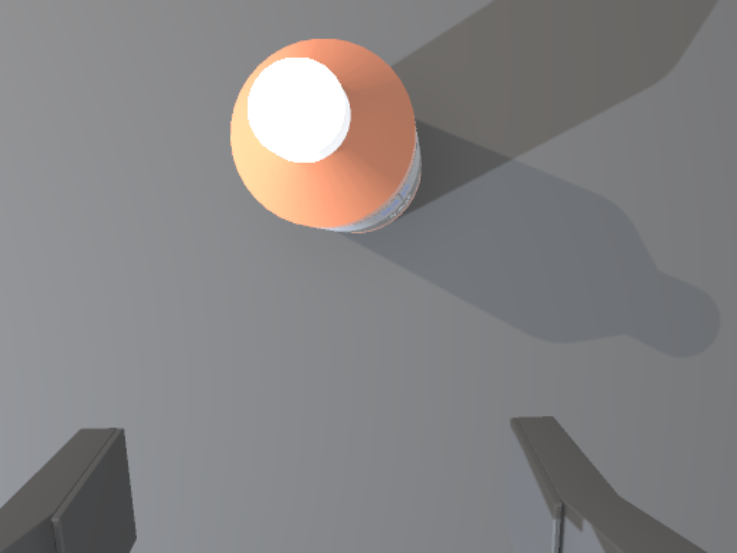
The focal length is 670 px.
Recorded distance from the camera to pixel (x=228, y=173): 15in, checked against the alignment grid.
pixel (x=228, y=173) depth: 15in.
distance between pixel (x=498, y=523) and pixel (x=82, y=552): 12in.
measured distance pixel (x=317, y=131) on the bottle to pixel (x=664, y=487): 11in.
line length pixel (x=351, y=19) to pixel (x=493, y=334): 8in.
